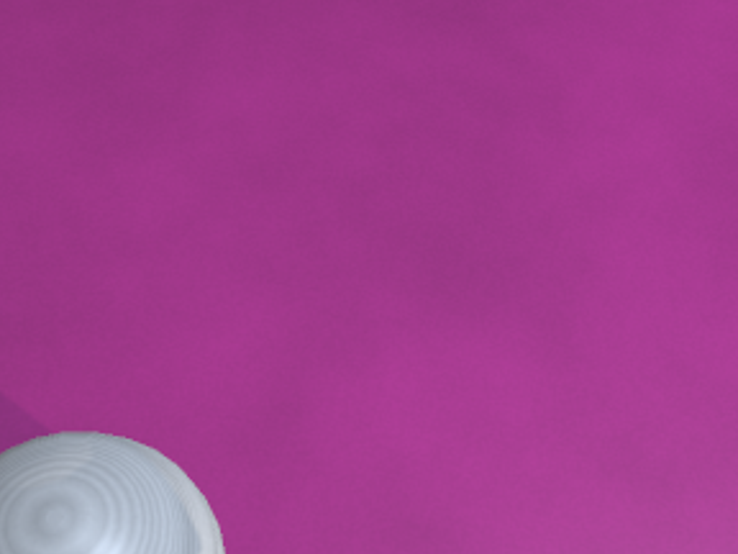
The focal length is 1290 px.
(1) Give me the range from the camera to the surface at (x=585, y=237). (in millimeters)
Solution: approx. 241 millimetres
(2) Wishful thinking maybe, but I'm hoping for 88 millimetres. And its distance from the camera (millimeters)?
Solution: approx. 241 millimetres
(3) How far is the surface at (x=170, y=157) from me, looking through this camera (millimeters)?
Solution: approx. 247 millimetres
